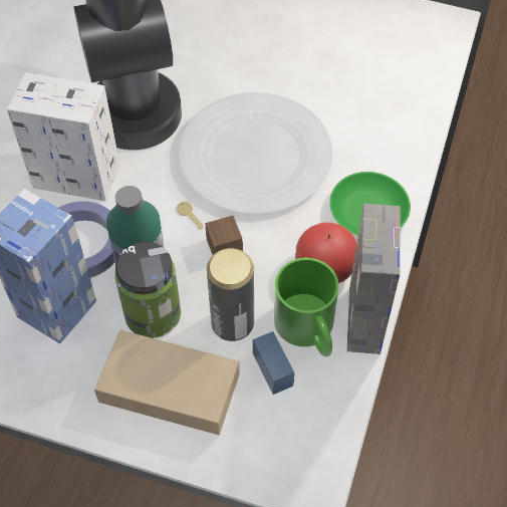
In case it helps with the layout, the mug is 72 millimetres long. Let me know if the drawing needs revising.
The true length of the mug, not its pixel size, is 72 millimetres.
